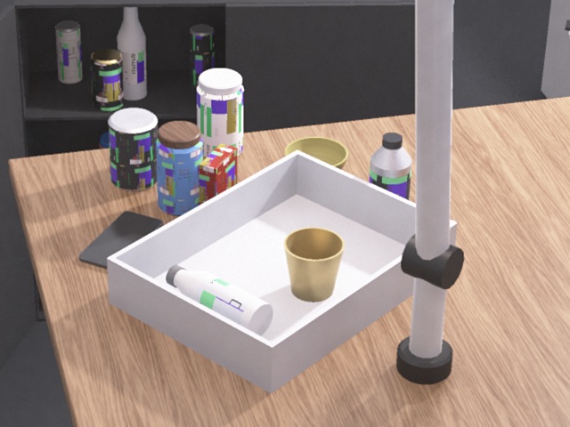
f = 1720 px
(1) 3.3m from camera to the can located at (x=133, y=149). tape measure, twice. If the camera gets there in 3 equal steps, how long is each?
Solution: 1.1m
